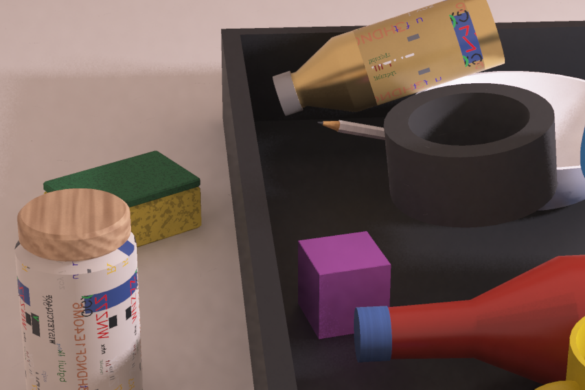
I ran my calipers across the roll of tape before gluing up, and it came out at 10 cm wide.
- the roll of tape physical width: 10 cm
